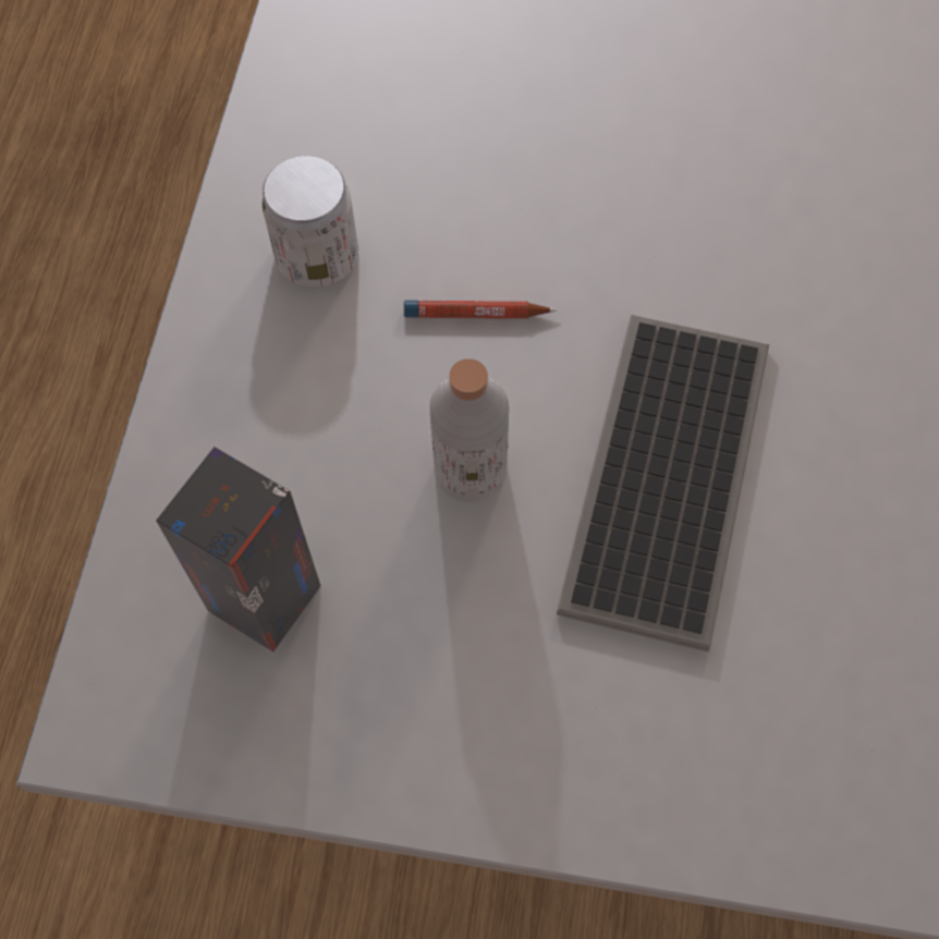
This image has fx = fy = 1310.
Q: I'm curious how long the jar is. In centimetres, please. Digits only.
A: 11.8
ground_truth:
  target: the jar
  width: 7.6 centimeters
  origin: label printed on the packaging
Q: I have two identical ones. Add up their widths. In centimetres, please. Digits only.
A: 15.2
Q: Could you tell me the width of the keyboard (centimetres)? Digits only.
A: 12.6
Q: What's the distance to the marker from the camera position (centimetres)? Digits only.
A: 118.7
